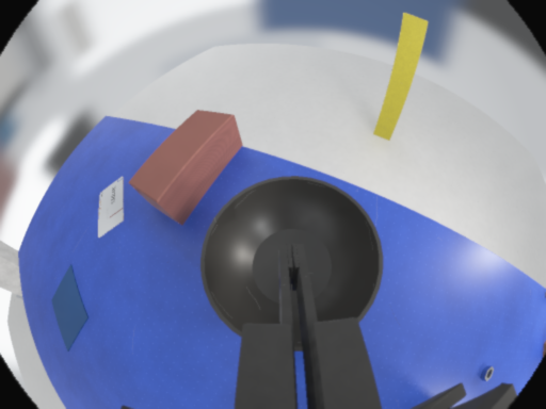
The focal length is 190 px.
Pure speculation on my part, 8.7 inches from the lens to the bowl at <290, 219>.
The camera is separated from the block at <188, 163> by 6.1 inches.
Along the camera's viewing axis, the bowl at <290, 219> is 6.3 inches out.
